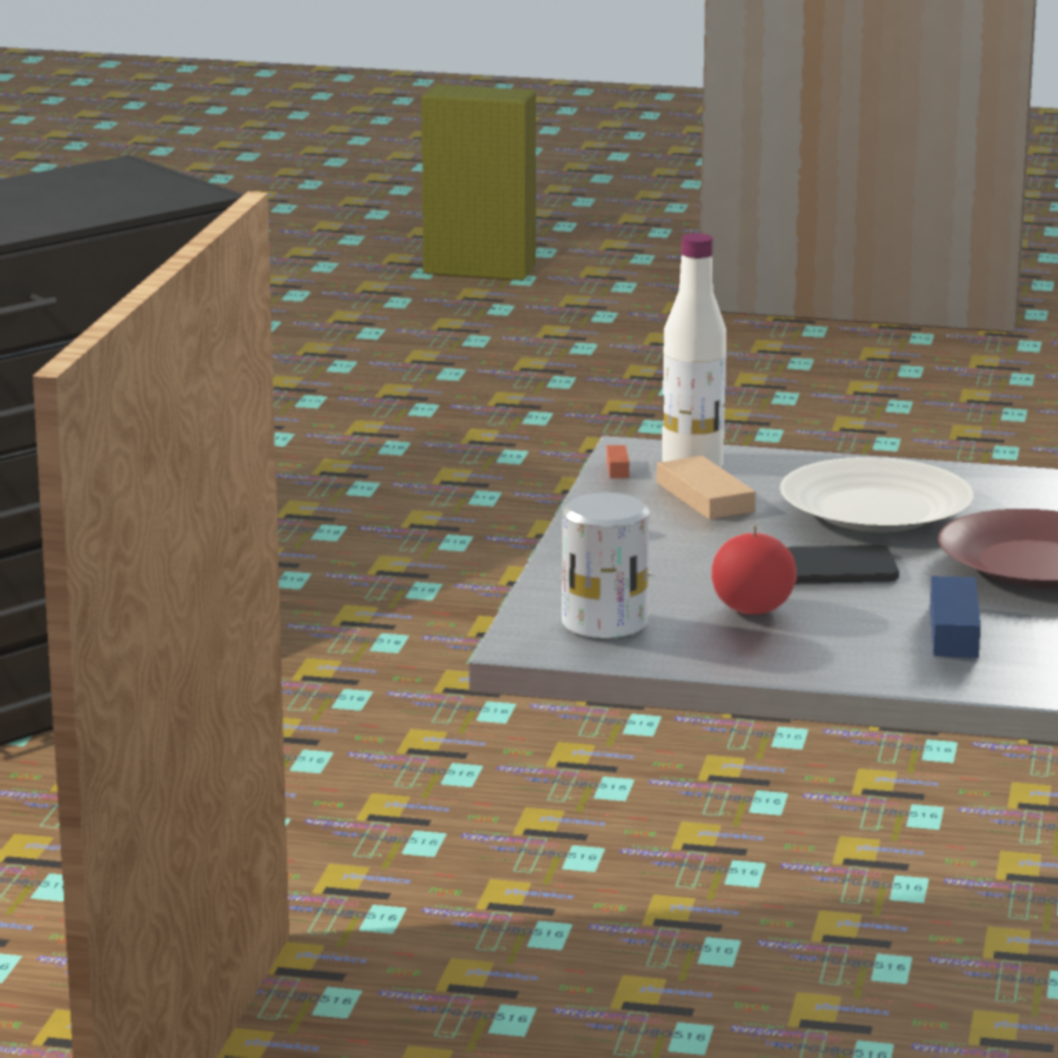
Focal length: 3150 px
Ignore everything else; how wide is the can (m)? 0.07 meters
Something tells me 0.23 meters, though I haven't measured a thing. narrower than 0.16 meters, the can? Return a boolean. true
